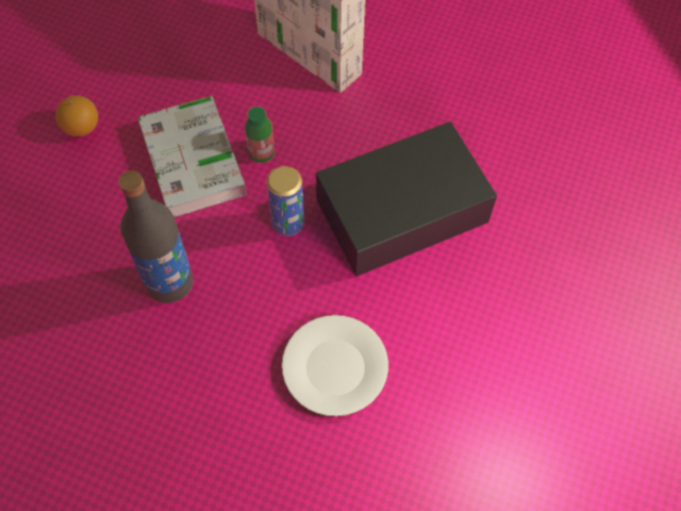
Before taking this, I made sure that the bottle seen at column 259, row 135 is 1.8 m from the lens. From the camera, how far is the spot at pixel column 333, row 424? It's 1.63 m away.
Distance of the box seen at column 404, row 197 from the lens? It's 1.72 m away.
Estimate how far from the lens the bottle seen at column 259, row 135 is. The camera is 1.8 m from the bottle seen at column 259, row 135.
